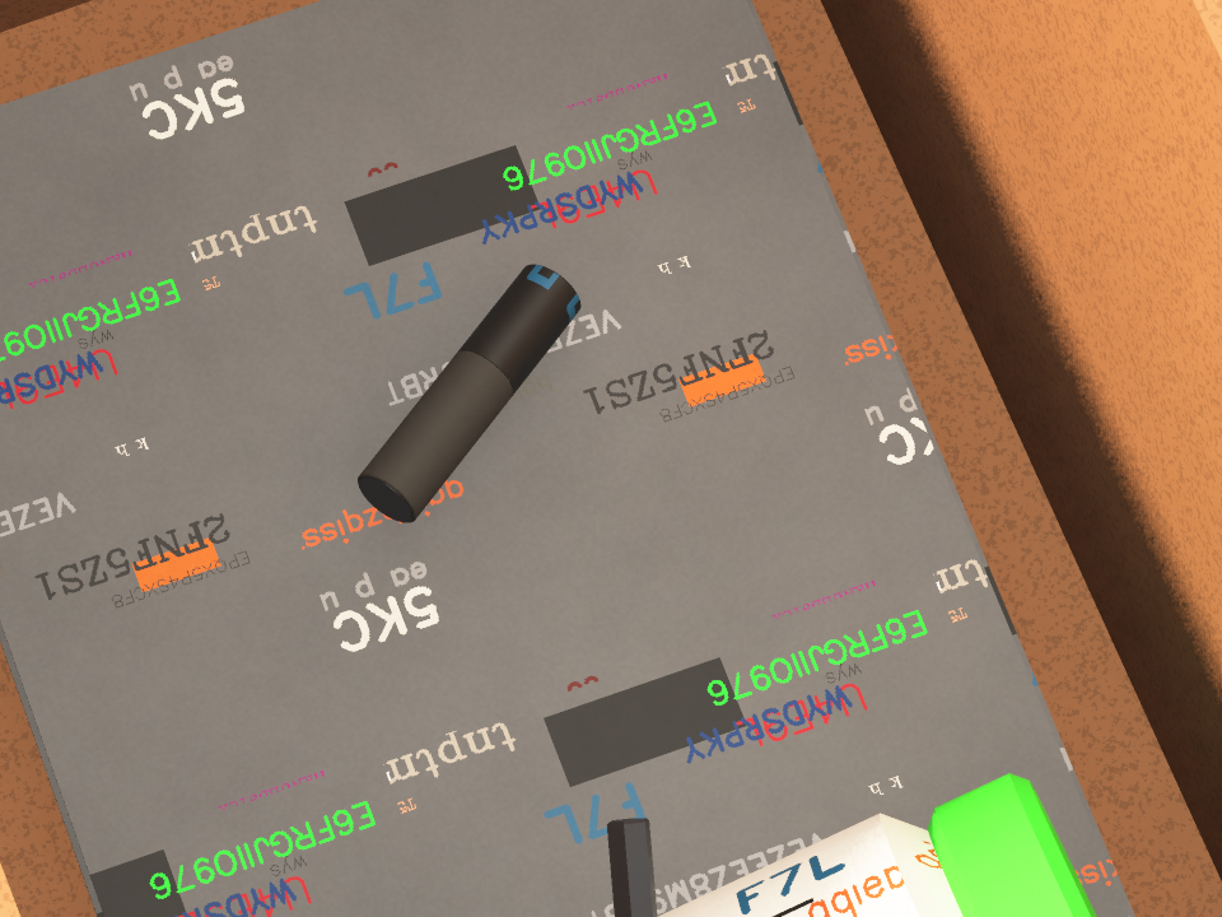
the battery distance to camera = 77.1cm
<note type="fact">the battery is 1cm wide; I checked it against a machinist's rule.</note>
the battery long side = 4.4cm
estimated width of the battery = 1cm
